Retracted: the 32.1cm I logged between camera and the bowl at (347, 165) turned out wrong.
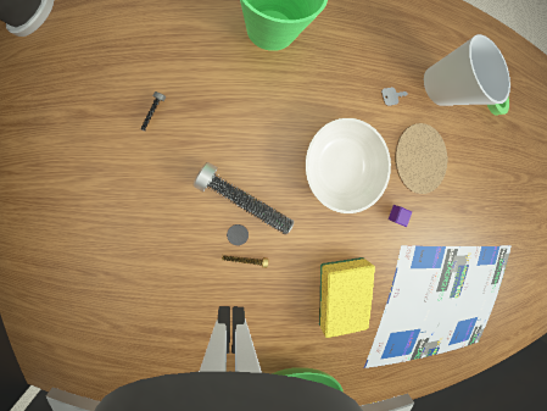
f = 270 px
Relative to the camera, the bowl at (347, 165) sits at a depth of 31.7cm.
